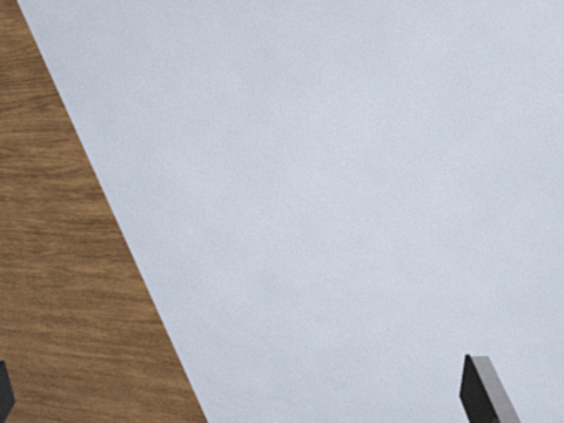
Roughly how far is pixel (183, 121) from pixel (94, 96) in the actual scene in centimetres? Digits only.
7.3
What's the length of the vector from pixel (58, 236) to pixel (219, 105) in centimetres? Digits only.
155.9
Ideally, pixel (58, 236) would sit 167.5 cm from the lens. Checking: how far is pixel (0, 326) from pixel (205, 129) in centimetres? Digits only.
215.9
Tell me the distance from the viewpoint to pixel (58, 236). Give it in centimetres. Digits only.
183.3
